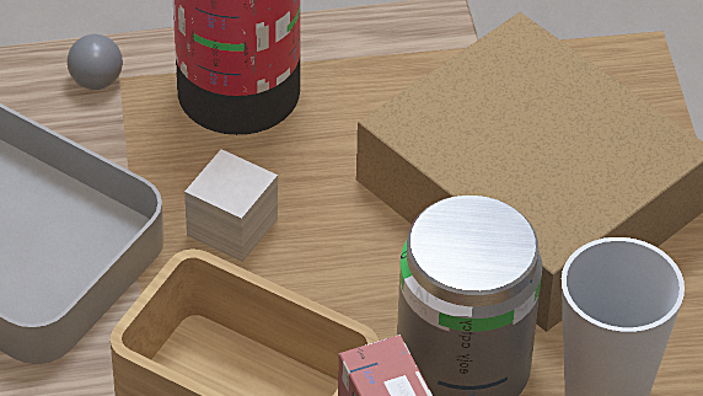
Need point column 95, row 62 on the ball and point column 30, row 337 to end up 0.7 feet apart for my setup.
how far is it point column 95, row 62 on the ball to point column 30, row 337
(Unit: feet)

about 0.8 feet

